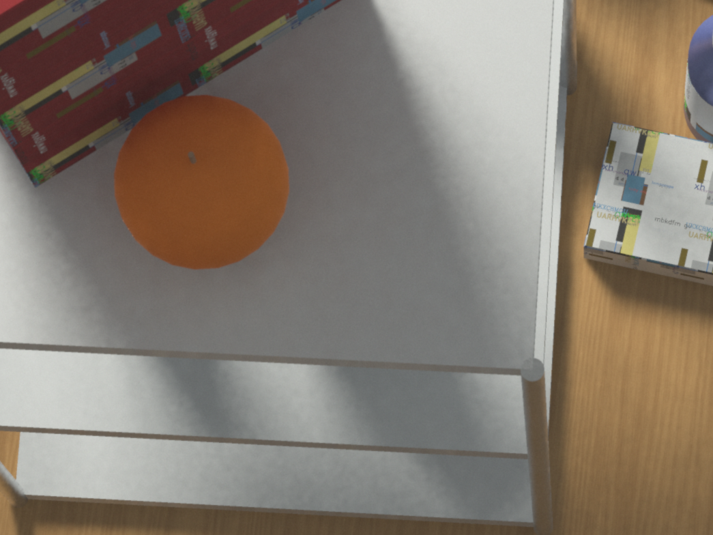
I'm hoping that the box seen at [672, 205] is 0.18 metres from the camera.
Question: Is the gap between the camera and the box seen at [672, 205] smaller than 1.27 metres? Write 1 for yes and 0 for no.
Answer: 0

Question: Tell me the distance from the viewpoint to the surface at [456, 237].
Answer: 1.6 metres

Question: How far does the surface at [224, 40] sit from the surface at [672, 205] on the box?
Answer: 0.46 metres

